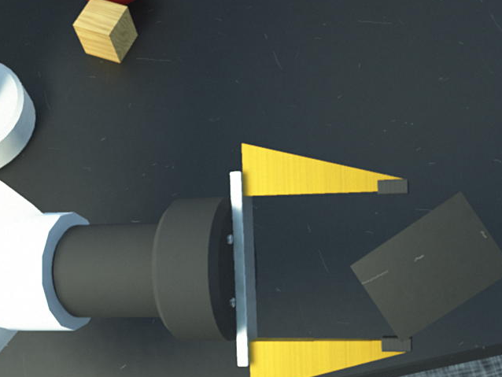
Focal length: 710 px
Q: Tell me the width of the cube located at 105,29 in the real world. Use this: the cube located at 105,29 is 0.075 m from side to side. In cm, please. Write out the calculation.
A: Real size = 7.5 cm (given)
No estimate is needed, so the answer is 7.5 cm.
